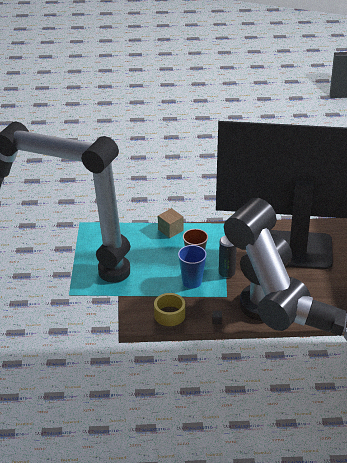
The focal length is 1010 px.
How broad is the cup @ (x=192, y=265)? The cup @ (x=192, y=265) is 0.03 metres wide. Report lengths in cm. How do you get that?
Physical size ~ 3.0 cm (your figure)
So the width is 3.0 cm.
